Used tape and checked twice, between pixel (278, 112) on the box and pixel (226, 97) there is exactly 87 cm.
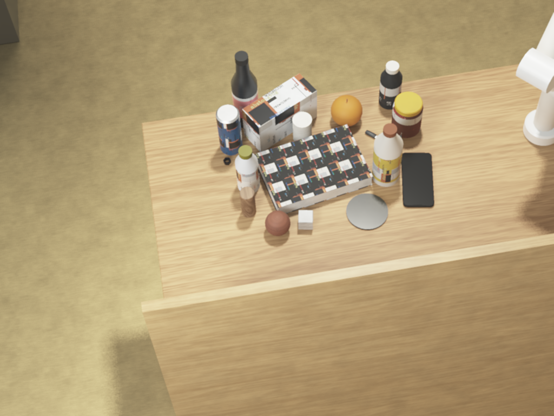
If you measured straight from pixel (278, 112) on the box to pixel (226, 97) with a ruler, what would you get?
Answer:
87 cm
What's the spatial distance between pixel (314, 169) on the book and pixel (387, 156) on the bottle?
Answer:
About 14 cm
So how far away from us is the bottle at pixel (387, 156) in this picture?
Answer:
About 175 cm
